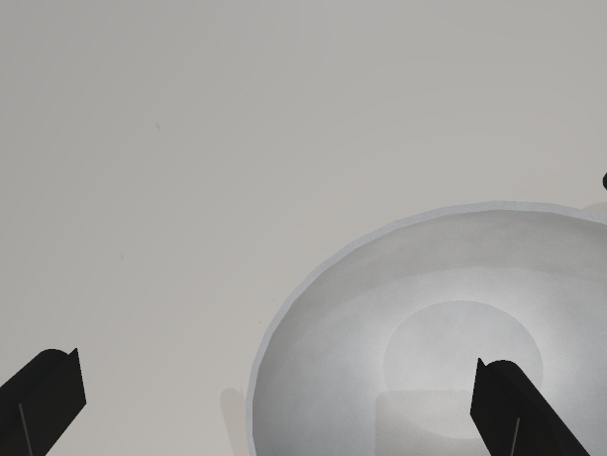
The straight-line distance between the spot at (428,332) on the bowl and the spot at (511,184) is 3.3 inches.
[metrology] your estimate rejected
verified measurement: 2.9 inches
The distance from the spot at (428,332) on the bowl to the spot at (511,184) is 2.9 inches.
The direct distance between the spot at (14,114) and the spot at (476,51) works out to 8.7 inches.
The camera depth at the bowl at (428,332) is 7.1 inches.
